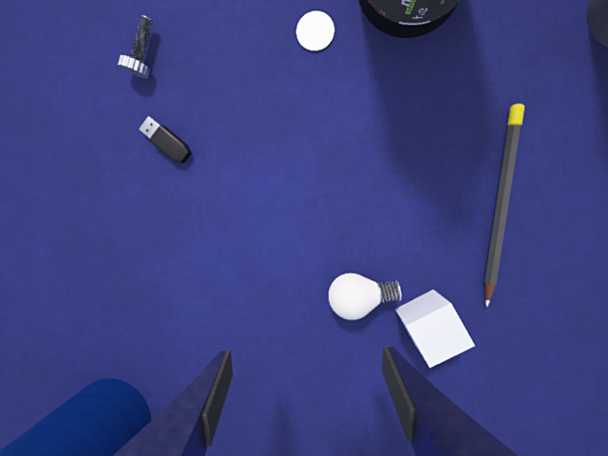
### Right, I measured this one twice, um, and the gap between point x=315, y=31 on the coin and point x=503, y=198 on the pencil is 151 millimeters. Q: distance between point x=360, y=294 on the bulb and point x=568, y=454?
175 millimeters

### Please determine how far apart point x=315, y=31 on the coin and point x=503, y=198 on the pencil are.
151 millimeters

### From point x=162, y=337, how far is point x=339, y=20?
237 millimeters

